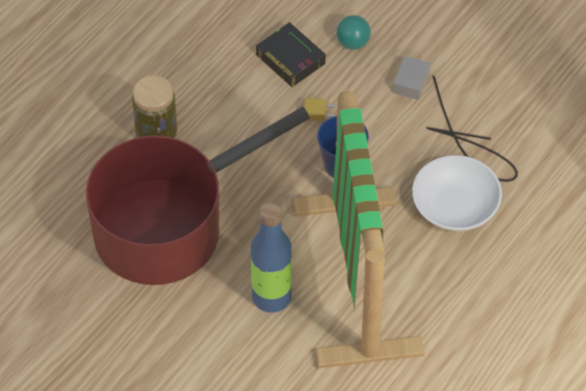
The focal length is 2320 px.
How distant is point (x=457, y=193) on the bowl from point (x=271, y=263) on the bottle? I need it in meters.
Close to 0.38 m.
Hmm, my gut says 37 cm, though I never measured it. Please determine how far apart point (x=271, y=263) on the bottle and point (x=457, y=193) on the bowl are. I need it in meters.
Around 0.38 m, point to point.
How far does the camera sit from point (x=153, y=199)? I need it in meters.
Estimated at 3.61 m.
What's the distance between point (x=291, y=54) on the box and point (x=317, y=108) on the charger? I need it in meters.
Around 0.11 m.
